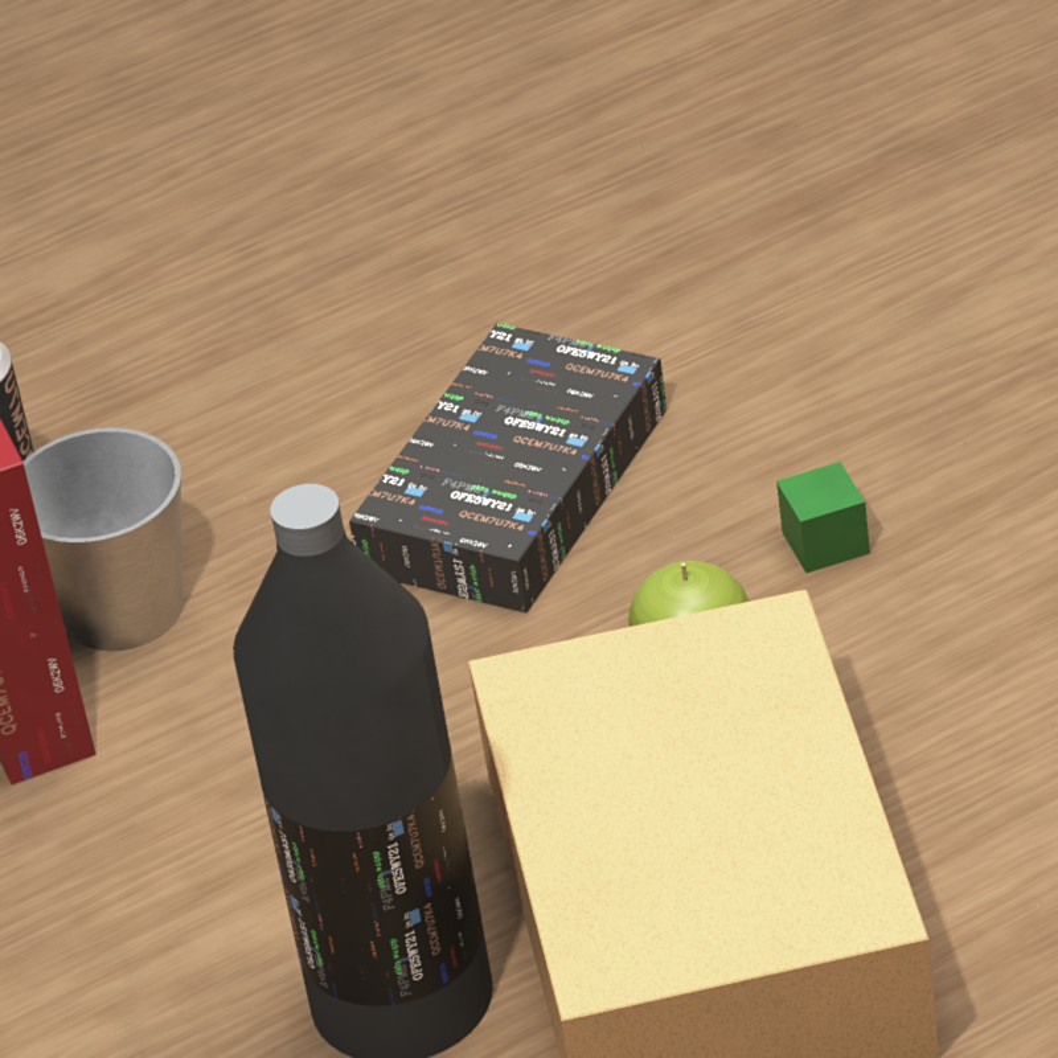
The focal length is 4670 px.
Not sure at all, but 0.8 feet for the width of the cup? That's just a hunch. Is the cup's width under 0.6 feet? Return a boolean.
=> true
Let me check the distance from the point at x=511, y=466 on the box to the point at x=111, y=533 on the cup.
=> roughly 0.7 feet
